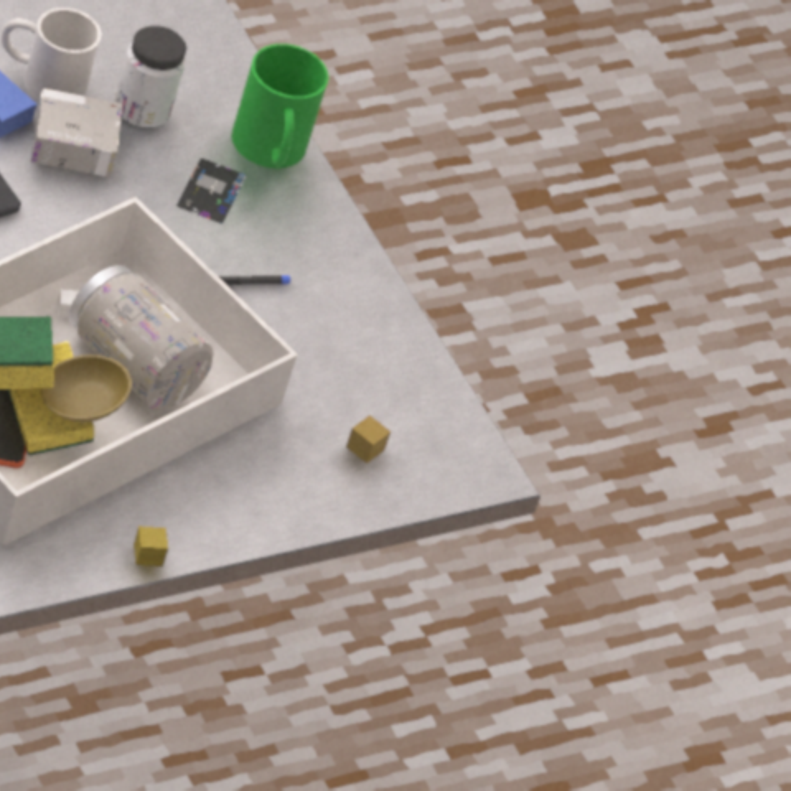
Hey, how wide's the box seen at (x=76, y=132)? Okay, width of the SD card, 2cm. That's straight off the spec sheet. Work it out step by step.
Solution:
Depth ≈ 520.4 cm
Endpoints: (34, 124), (117, 140)
Apparent size = sqrt((117 - 34)^2 + (140 - 124)^2) = 85 px
Focal length ≈ 4870 px
True size = depth * apparent size / focal length = 520.4 * 85 / 4870 = 9.1 cm
